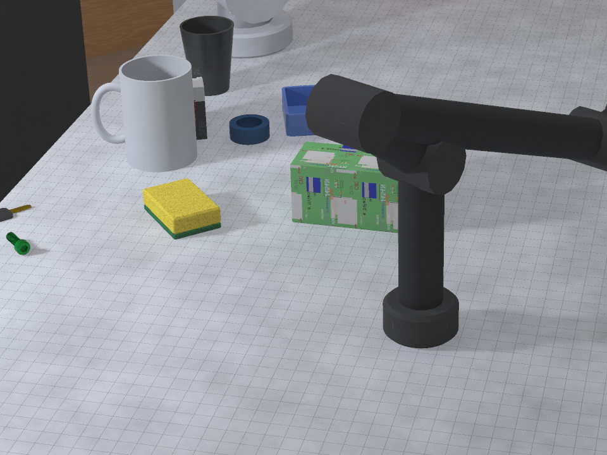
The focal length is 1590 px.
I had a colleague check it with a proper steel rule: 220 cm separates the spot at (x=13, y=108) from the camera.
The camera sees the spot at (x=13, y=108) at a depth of 220 cm.
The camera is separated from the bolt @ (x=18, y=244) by 147 cm.
